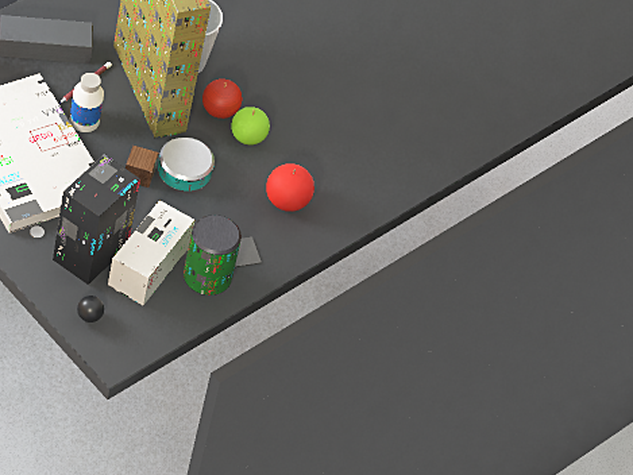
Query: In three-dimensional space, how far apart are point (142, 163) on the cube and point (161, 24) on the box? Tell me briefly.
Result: Straight line: 0.7 feet.
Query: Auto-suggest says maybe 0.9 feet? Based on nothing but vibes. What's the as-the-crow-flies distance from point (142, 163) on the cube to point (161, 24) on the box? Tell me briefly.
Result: Somewhere around 0.7 feet.
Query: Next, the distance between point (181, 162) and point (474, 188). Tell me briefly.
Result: ~4.4 feet
